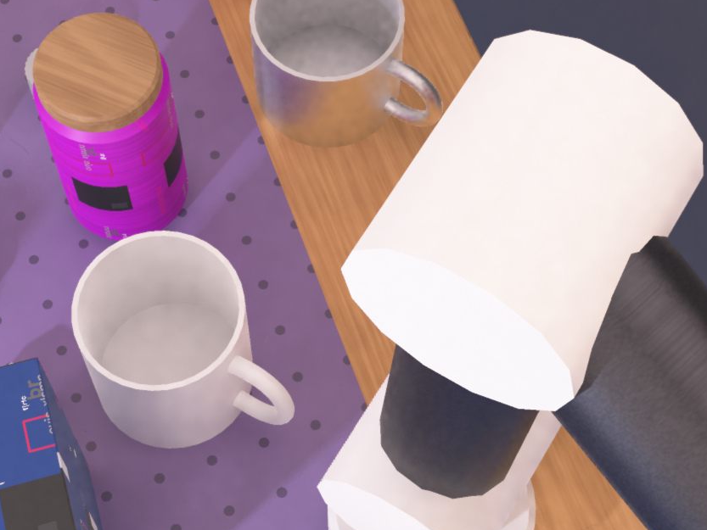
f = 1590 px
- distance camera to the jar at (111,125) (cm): 83
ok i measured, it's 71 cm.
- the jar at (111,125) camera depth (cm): 71
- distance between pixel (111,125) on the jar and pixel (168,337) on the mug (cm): 13
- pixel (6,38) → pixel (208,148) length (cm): 13
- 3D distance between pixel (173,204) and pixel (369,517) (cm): 23
